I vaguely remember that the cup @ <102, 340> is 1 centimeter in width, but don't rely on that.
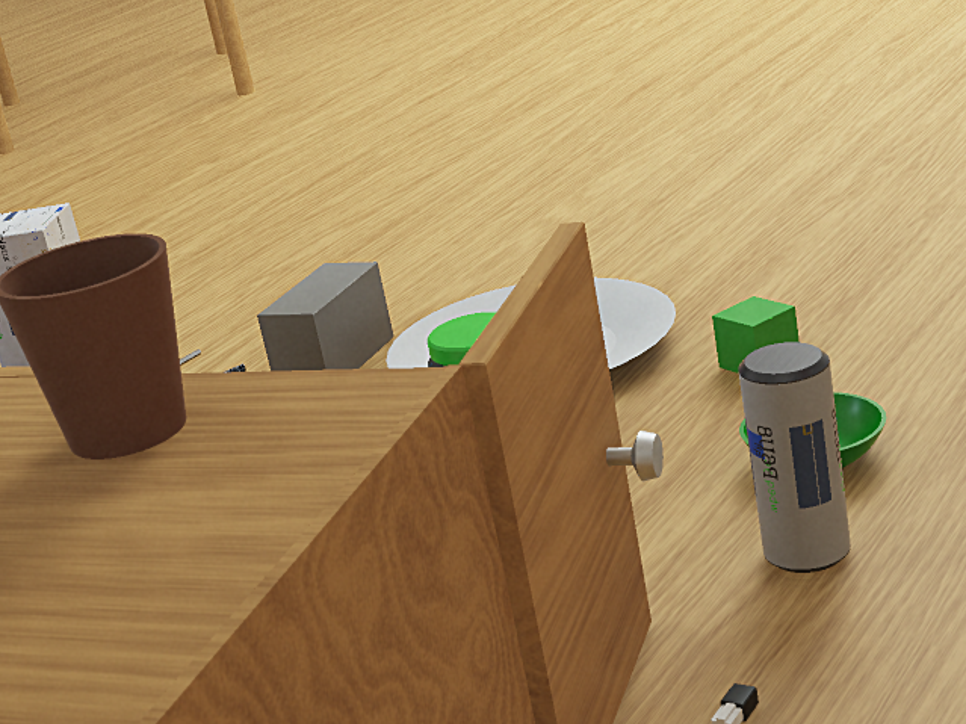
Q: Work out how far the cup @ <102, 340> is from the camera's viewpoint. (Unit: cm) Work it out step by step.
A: True span ≈ 6.4 cm
Endpoints: (33, 371), (174, 324)
Span in the image = √((174 − 33)² + (371 − 324)²) = 149 px
Focal length ≈ 1710 px
Distance = focal length × true span / span in the image = 1710 × 6.4 / 149 = 73.4 cm
